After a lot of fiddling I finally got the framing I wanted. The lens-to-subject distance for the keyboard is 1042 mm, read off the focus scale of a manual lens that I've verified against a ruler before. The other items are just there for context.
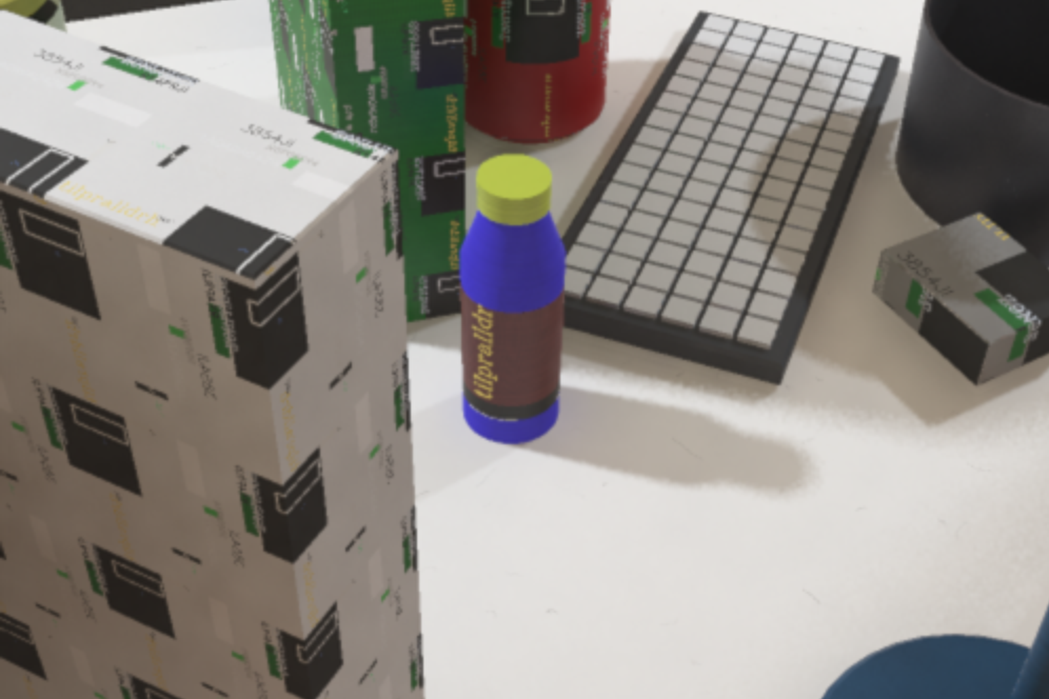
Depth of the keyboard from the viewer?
The depth is 1042 mm.
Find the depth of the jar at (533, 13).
Depth: 1025 mm.
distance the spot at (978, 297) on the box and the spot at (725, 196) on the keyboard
I get 194 mm.
